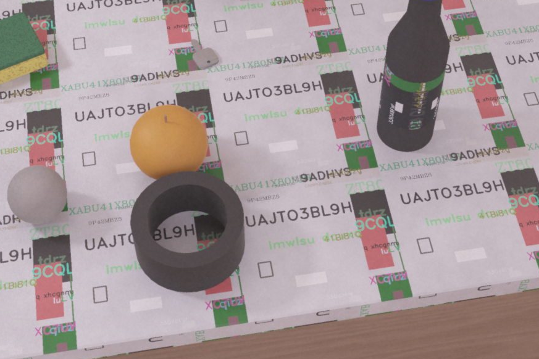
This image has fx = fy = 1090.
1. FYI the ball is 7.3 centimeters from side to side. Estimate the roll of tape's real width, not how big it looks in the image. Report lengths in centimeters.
13.6
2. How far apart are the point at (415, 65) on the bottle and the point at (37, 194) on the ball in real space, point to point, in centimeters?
49.2
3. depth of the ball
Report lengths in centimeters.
135.5
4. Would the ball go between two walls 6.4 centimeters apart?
No
